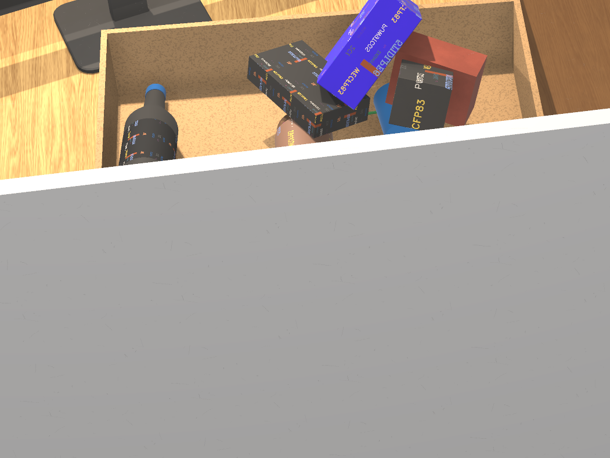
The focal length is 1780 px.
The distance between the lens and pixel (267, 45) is 2.58 m.
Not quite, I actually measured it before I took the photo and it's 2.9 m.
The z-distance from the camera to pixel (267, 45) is 2.9 m.
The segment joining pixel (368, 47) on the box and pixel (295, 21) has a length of 0.24 m.
